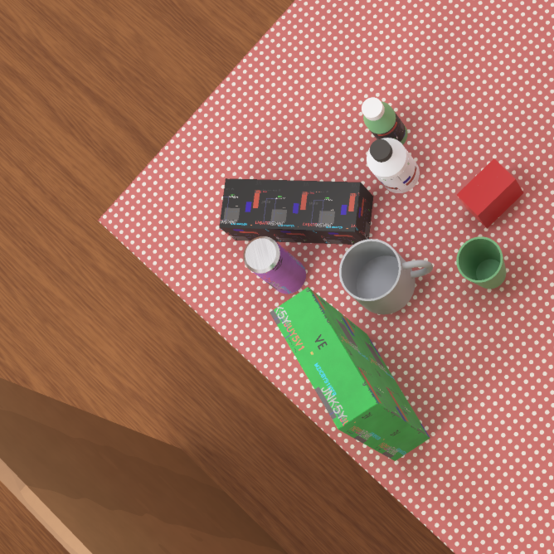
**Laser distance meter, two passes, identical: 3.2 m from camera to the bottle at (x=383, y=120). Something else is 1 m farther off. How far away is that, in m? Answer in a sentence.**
It works out to 4.2 m.

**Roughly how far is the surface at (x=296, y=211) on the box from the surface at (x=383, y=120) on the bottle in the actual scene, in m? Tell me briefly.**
Straight line: 0.24 m.

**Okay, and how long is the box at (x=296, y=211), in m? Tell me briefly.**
0.29 m.

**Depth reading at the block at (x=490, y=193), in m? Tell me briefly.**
3.16 m from the camera.

